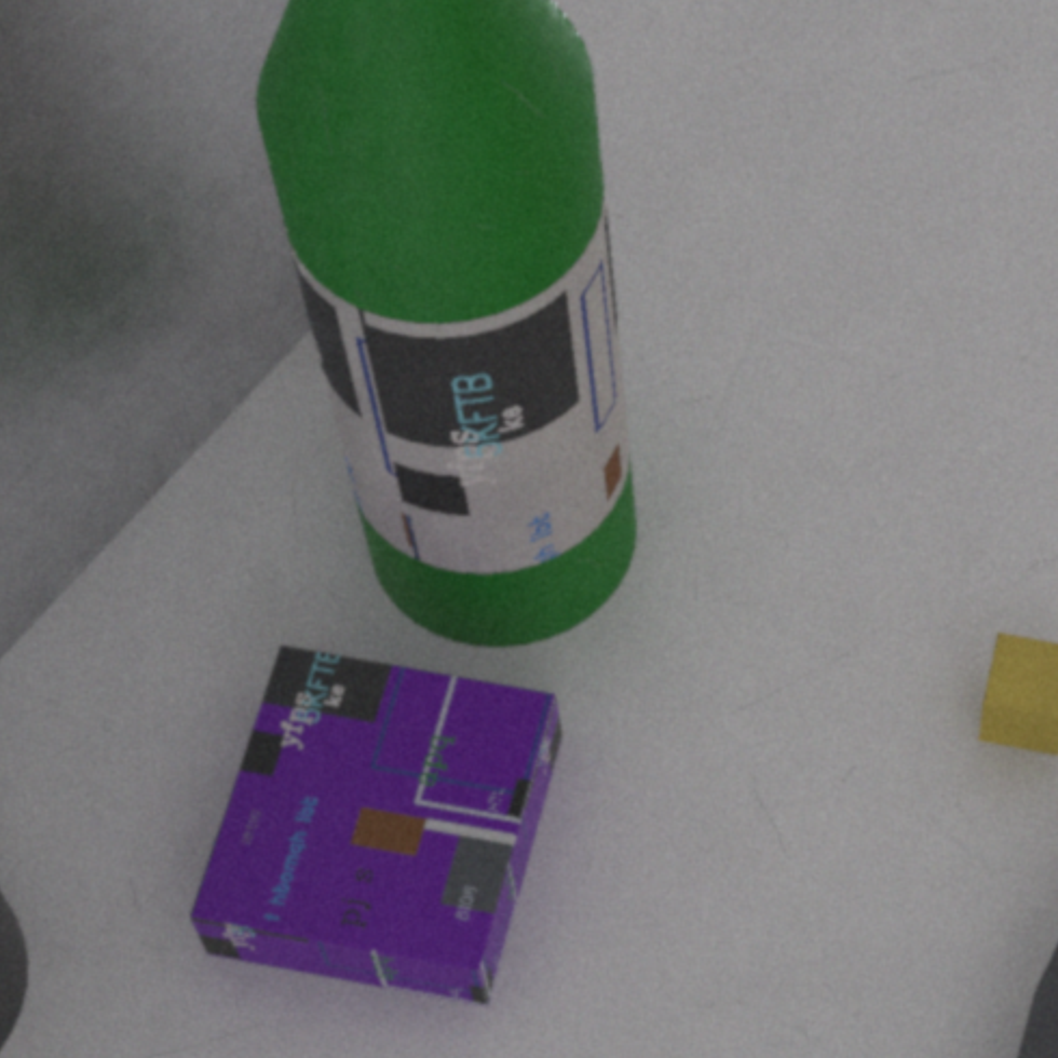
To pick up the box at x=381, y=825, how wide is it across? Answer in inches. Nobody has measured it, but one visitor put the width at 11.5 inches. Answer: Close to 3.1 inches.
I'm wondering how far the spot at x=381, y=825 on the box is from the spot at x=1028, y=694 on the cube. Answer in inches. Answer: Close to 6.9 inches.
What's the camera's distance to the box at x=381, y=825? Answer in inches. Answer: The box at x=381, y=825 sits about 28.4 inches away.
